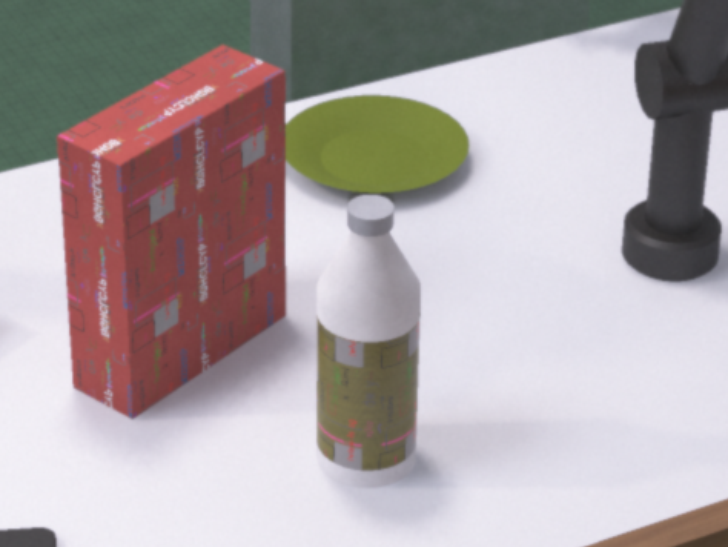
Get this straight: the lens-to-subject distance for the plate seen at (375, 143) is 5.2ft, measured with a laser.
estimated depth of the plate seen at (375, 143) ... 5.2ft
